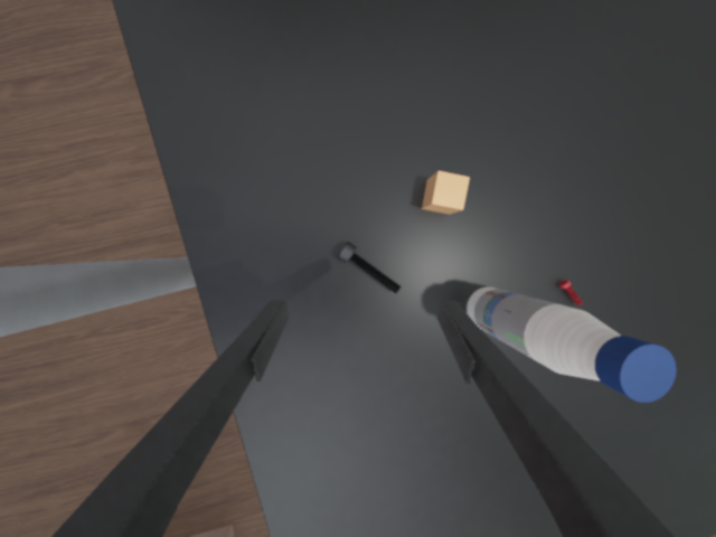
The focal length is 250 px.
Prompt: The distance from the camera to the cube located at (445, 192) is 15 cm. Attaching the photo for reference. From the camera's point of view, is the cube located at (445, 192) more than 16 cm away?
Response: no

